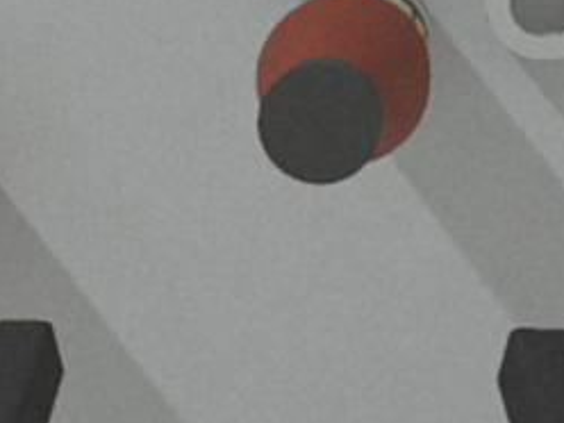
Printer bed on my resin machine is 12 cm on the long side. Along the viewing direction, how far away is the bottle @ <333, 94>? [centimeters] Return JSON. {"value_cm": 17.2}
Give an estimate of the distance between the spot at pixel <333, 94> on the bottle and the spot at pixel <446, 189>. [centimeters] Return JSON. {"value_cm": 19.5}
